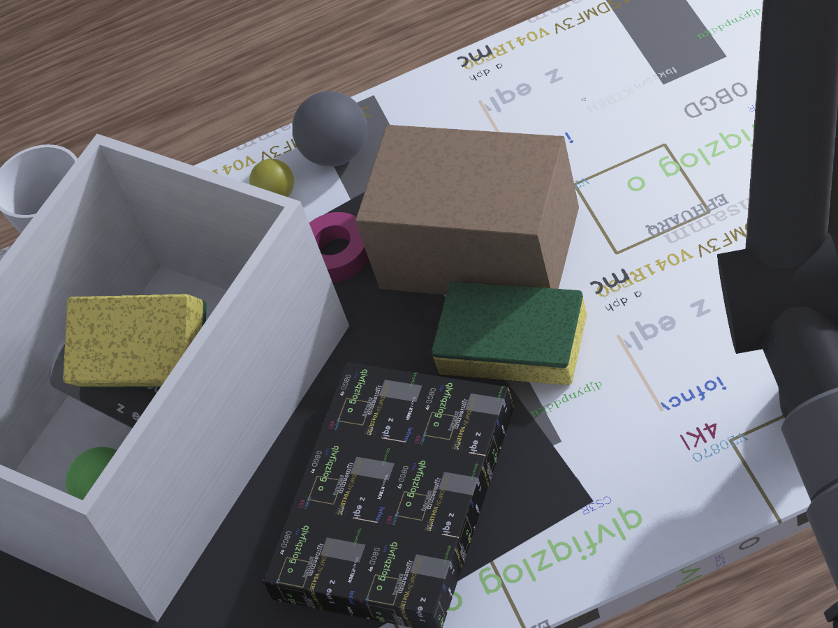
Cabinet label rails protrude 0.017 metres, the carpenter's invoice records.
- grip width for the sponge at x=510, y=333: 0.08 metres
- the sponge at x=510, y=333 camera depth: 1.59 metres
